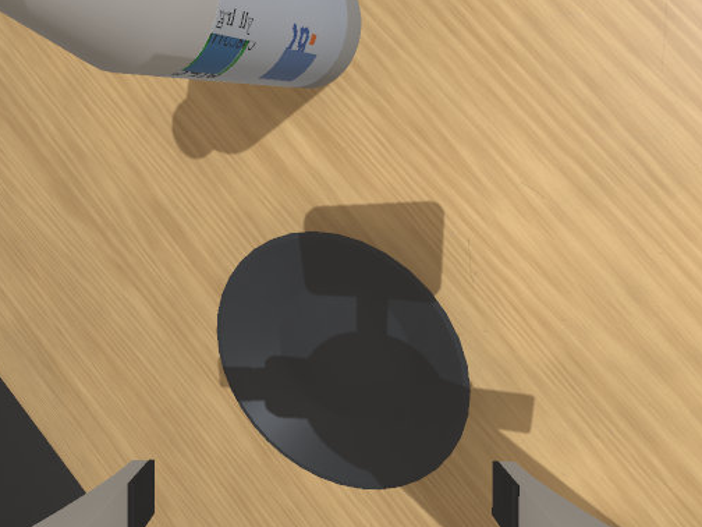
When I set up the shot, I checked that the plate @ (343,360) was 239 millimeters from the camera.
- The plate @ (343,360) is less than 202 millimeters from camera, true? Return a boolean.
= false
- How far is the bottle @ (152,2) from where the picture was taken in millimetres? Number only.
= 105
